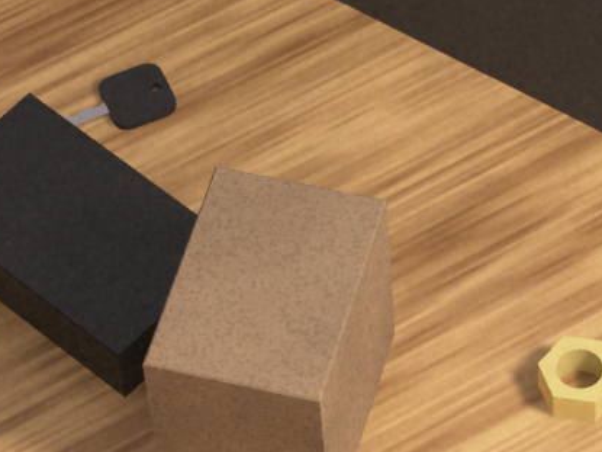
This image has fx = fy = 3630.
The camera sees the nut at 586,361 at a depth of 50.5 inches.
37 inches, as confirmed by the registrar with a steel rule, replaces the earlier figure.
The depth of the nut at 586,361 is 37 inches.
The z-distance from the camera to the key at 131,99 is 39.4 inches.
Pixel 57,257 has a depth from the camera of 37.4 inches.
